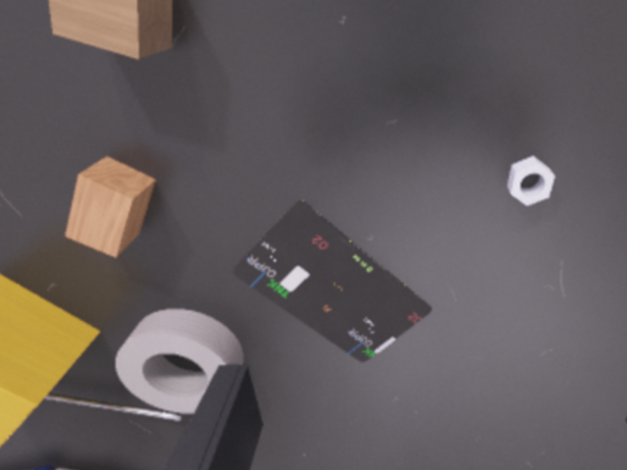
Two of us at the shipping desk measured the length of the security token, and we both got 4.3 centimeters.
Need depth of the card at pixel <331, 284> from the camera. I'd say 22.7 centimeters.
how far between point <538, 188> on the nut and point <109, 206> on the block Just about 17.3 centimeters.
